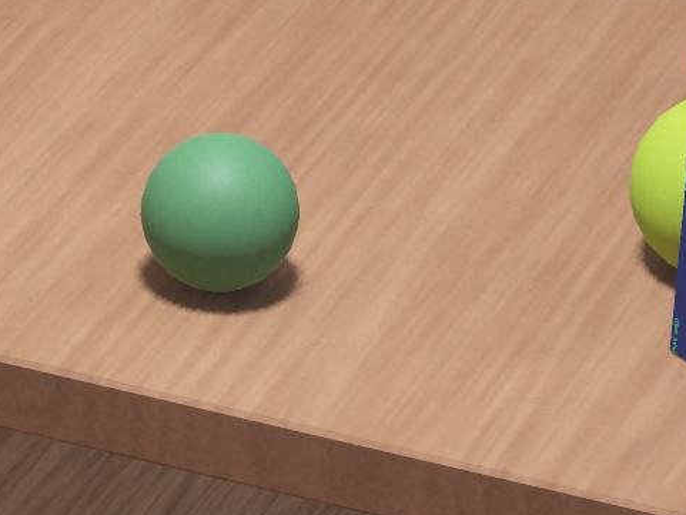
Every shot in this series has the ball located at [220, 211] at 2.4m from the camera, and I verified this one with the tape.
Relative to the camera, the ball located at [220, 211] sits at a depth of 2.4m.
